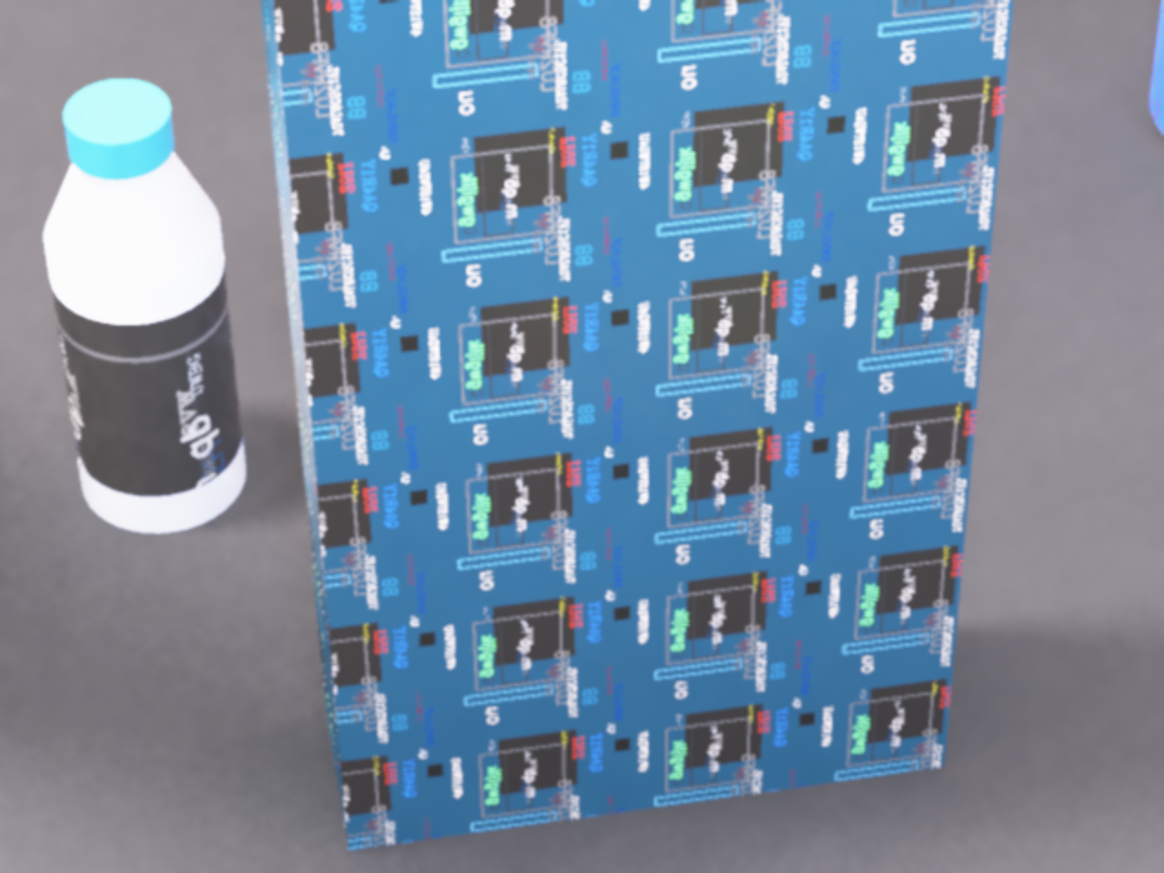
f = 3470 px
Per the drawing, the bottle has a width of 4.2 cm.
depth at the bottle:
85.4 cm.
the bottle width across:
4.2 cm.
